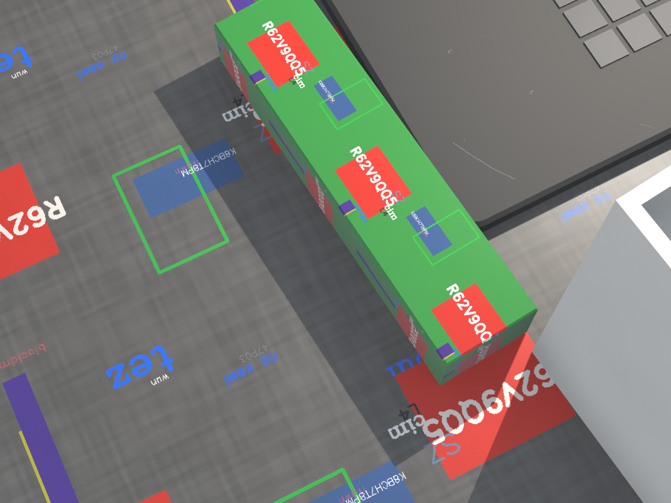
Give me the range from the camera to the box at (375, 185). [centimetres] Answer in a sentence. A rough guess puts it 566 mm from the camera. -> The box at (375, 185) is at a depth of 50.1 centimeters.
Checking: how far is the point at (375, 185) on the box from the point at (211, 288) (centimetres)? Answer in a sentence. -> As the crow flies, the point at (375, 185) on the box to the point at (211, 288) is 9 centimeters.
